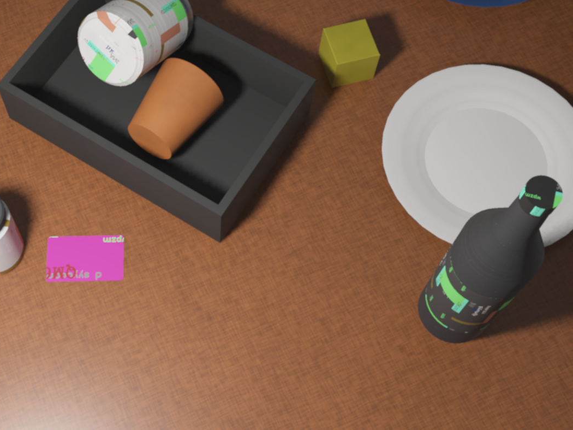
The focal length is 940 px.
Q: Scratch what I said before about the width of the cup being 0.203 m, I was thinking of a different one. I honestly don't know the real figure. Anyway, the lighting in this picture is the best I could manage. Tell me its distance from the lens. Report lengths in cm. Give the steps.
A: Physical size ≈ 7.1 cm
Endpoints: (150, 87), (195, 132)
Size in the image = sqrt((195 - 150)^2 + (132 - 87)^2) = 64 px
Depth = focal length * physical size / size in the image = 940 * 7.1 / 64 = 104.3 cm
